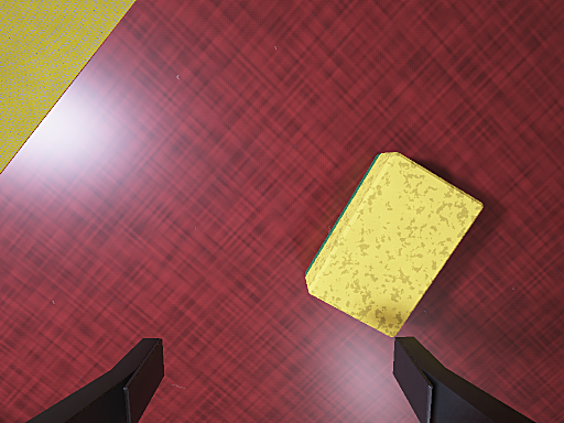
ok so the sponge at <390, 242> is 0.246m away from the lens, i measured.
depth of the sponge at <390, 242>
0.246m
